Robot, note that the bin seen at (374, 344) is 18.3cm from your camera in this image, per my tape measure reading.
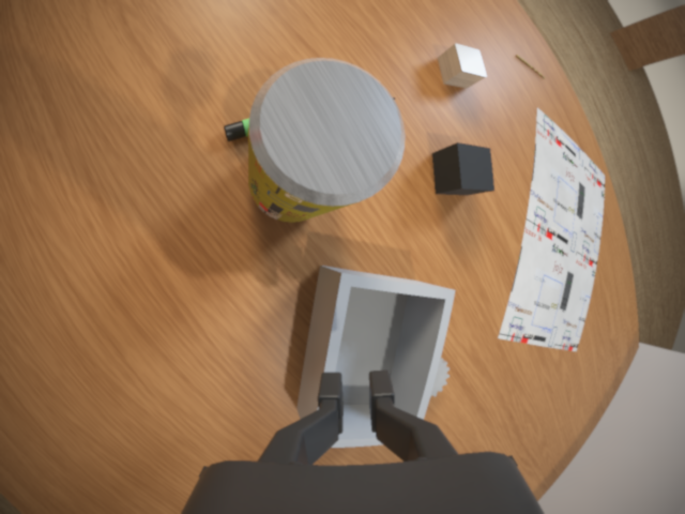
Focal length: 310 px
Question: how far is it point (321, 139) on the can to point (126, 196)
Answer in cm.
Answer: 12.6 cm

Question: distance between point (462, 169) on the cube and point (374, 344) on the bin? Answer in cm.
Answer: Straight line: 11.8 cm.

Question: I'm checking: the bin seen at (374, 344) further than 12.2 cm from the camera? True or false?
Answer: true

